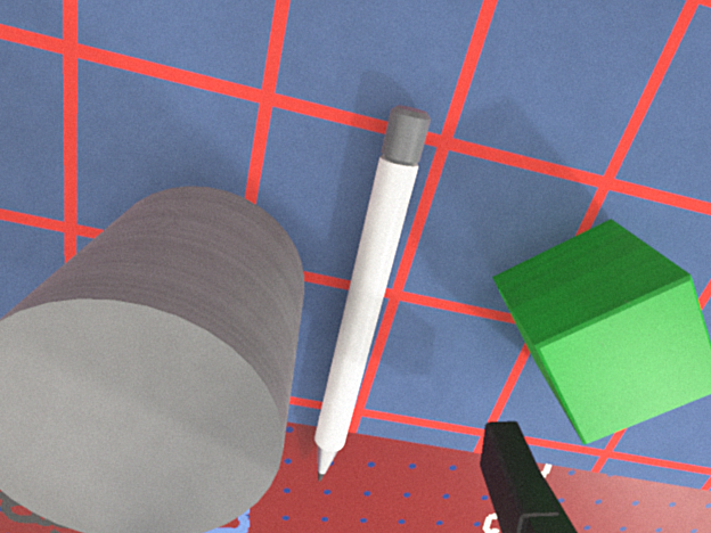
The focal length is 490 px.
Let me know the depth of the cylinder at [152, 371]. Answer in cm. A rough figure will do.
7 cm
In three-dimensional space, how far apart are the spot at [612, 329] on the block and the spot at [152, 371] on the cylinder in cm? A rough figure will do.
8 cm
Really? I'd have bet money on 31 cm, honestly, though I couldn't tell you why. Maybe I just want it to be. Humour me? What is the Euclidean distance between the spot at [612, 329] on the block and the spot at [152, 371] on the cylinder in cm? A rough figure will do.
8 cm
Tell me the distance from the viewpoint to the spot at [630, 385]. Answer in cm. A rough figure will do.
10 cm
